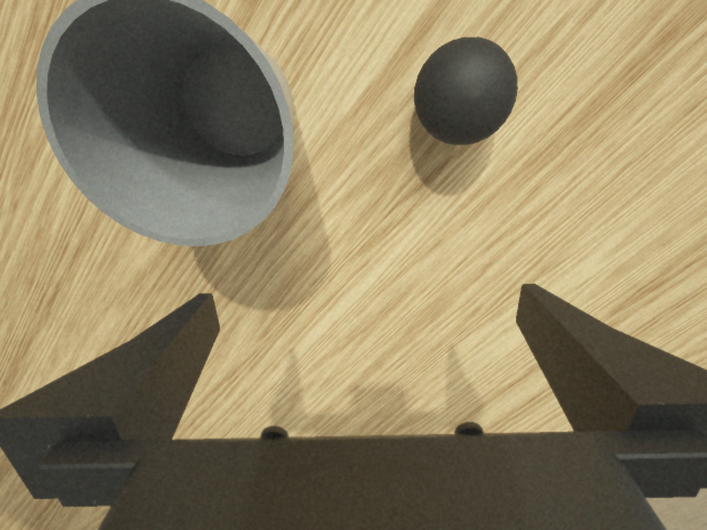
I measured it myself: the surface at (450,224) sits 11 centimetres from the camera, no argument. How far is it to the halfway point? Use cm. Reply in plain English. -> That comes to 5.5 centimetres.
